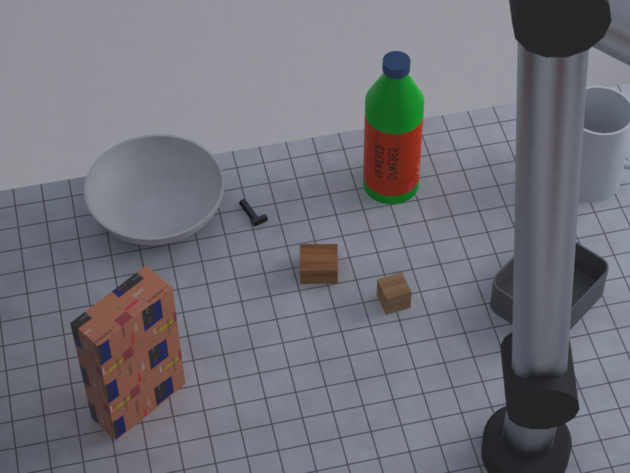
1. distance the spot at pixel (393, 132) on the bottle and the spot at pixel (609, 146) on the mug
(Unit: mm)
approx. 244 millimeters
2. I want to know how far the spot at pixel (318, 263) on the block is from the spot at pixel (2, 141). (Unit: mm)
approx. 1536 millimeters
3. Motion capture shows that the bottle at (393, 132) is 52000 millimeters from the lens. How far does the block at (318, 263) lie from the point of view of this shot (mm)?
approx. 1672 millimeters
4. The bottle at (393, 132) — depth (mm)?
I think there's been a mix-up: it looks like 1664 millimeters, not 52000 millimeters.
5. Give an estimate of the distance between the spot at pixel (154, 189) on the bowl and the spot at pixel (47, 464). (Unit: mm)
approx. 375 millimeters
